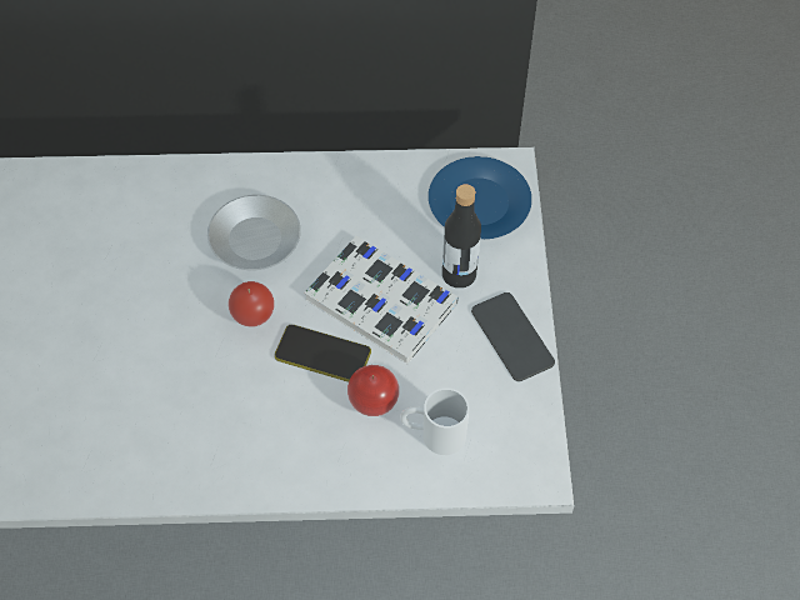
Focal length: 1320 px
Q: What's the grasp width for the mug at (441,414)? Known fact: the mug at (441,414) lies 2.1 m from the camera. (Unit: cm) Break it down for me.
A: Distance ≈ 210.0 cm (given)
Opposite edges: (423, 437), (464, 396)
Apparent span = √((464 − 423)² + (437 − 396)²) = 58 px
Physical span = distance × apparent span ÷ focal length = 210.0 × 58 ÷ 1320 = 9.2 cm
